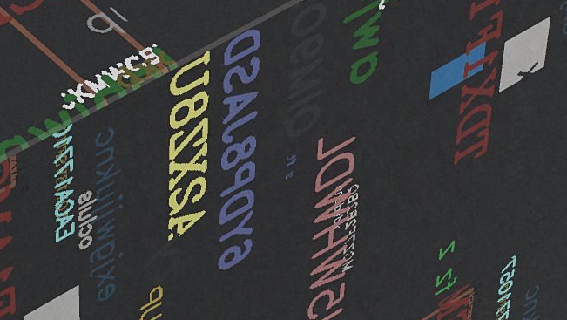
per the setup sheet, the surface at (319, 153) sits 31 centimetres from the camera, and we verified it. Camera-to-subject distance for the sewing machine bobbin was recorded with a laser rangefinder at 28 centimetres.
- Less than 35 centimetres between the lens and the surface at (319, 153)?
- yes
